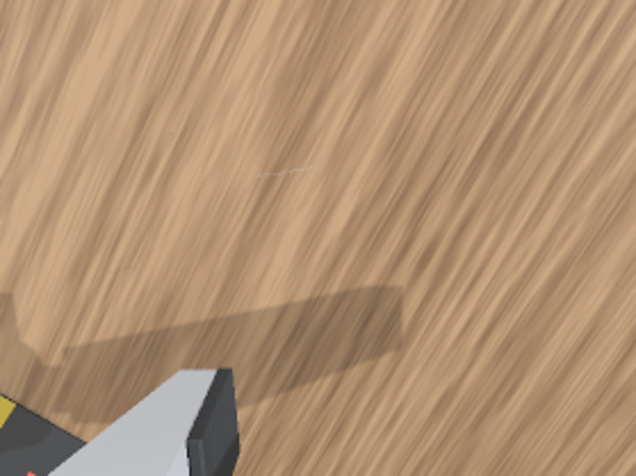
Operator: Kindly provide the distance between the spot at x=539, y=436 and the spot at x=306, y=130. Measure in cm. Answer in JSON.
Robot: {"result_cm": 10.4}
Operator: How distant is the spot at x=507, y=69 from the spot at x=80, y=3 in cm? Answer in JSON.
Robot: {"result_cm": 9.8}
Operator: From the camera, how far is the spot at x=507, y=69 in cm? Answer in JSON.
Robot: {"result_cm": 19.4}
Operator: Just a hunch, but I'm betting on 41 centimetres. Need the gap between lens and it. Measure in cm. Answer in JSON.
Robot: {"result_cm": 19.4}
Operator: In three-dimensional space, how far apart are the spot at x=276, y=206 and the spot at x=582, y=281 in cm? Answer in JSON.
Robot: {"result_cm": 7.9}
